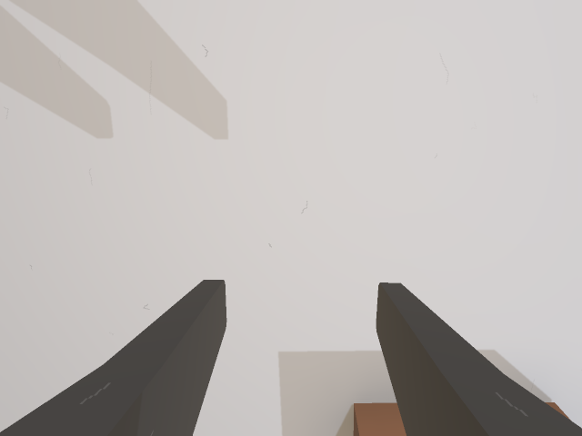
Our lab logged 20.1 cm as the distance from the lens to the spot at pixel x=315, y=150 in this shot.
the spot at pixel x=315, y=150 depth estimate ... 20.1 cm
